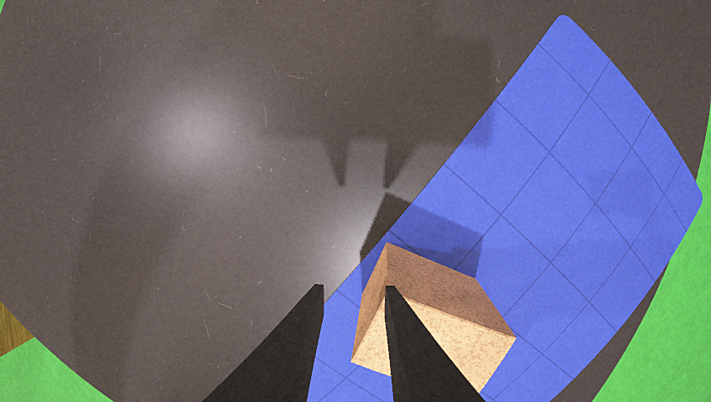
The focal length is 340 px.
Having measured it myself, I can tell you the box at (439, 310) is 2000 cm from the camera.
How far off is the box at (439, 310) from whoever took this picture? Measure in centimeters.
2000 cm can't be right. It looks like about 14.4 cm.
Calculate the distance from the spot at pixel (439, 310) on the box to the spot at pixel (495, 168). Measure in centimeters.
~11.5 cm
